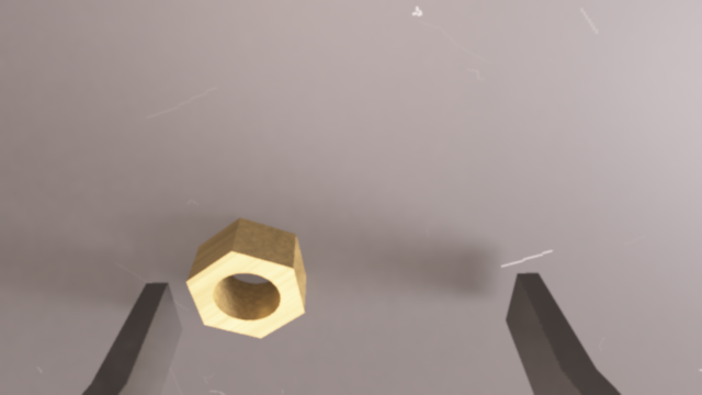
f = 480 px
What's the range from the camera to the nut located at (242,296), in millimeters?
128 mm
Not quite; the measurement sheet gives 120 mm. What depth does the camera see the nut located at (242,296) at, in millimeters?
120 mm
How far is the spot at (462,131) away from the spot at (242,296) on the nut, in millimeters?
66 mm
